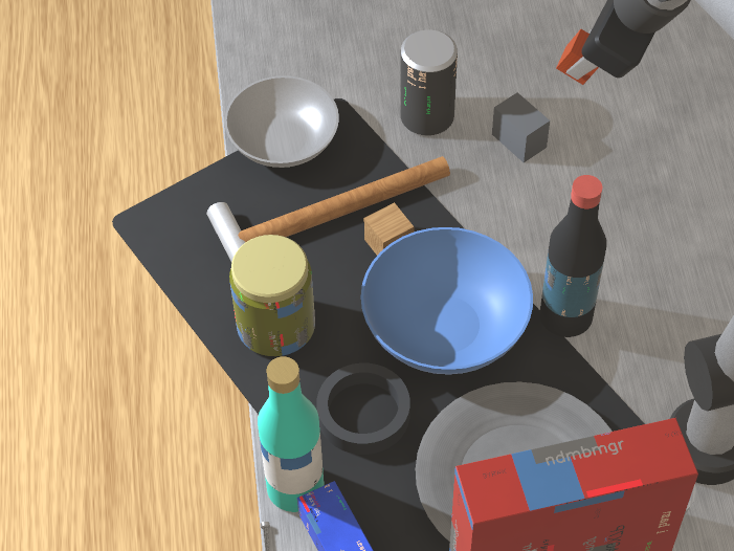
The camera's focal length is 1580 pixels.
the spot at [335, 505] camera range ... 1.6 m.
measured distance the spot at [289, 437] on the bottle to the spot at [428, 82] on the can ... 0.52 m.
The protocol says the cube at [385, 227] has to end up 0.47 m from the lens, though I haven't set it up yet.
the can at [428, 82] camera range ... 1.85 m.
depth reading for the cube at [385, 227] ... 1.8 m.
